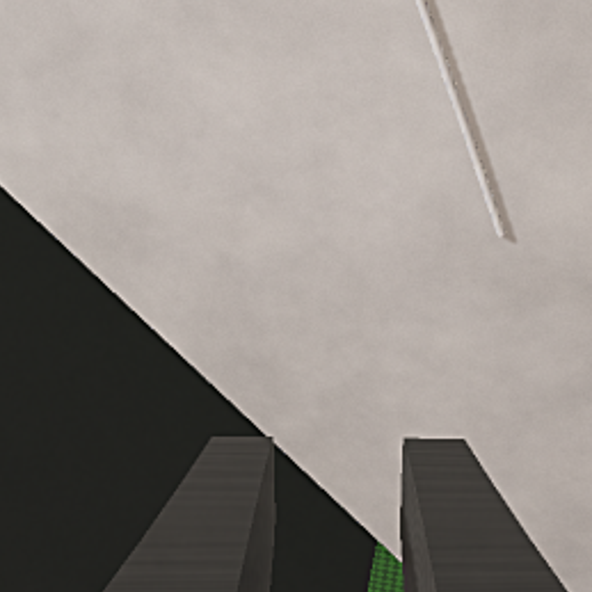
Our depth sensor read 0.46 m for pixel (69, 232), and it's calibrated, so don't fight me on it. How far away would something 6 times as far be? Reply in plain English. That comes to 2.76 m.
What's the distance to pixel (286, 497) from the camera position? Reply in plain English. That's 0.916 m.
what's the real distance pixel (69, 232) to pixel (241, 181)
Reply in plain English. 0.098 m
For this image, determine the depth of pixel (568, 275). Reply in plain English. The depth is 0.409 m.
